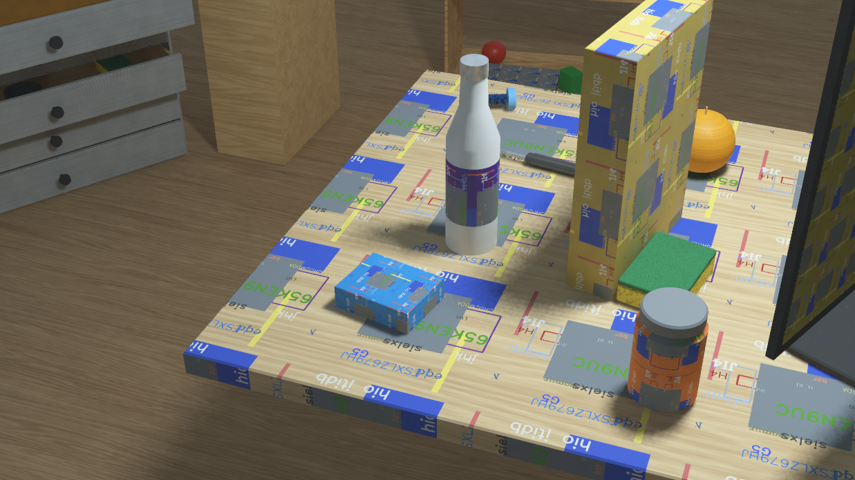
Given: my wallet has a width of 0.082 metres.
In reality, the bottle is 0.058 metres wide.
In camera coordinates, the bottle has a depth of 1.206 metres.
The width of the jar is 0.065 metres.
